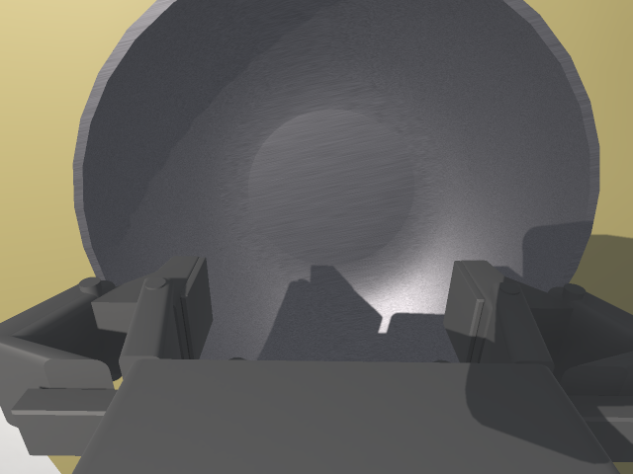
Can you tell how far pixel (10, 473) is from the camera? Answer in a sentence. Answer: Seen from the camera, pixel (10, 473) lies at a depth of 1488 mm.
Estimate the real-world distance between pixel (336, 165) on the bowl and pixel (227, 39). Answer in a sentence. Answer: Measured point to point, pixel (336, 165) on the bowl and pixel (227, 39) are 64 mm apart.
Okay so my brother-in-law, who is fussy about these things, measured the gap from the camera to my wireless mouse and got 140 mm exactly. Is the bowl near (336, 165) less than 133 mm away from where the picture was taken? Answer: no
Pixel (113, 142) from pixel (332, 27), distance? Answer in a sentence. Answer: Measured in 3D, the distance from pixel (113, 142) to pixel (332, 27) is 82 mm.
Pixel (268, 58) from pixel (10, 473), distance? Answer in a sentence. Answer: The 3D distance between pixel (268, 58) and pixel (10, 473) comes to 1915 mm.
